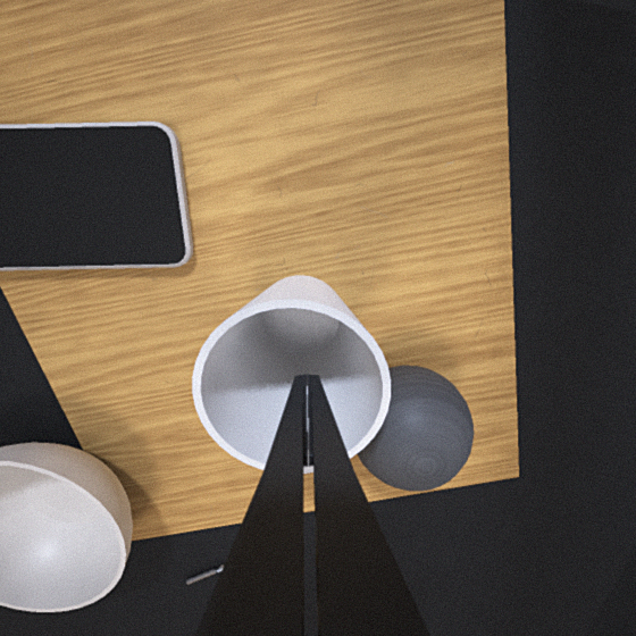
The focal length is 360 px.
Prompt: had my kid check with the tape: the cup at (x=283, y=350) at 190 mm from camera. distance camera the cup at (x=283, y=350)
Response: That's 190 mm.

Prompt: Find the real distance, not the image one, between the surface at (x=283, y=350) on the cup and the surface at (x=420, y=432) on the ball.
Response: 79 mm

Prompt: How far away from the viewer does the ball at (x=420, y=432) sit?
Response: That's 147 mm.

